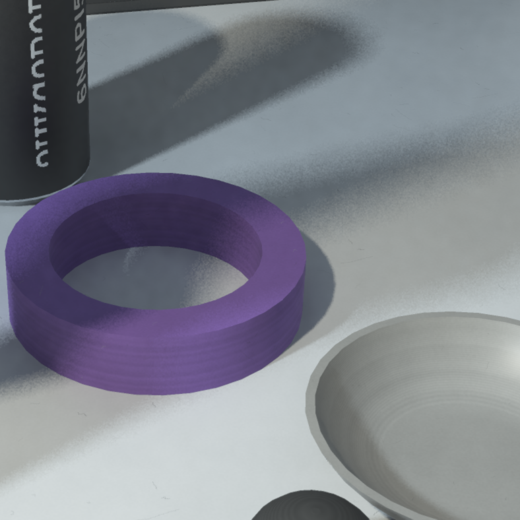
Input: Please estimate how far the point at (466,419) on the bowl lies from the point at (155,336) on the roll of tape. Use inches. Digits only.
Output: 4.1
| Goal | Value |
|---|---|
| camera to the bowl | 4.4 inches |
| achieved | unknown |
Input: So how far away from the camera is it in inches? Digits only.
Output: 17.5
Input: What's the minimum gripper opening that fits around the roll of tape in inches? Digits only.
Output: 4
